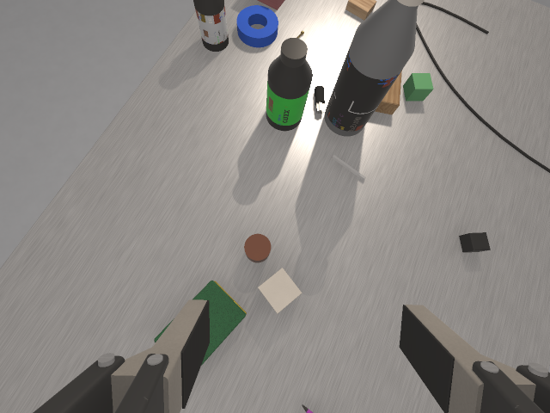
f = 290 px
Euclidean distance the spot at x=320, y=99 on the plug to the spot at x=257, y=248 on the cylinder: 251 mm.
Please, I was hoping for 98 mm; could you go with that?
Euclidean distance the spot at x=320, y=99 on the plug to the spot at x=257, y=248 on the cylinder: 251 mm.
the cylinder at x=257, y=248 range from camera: 356 mm.
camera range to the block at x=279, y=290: 339 mm.
